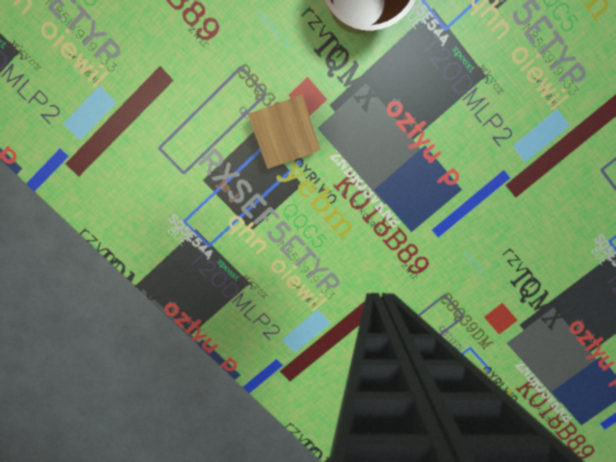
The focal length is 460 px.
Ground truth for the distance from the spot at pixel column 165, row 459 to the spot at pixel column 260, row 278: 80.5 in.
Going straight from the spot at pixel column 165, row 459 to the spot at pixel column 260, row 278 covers 80.5 in.
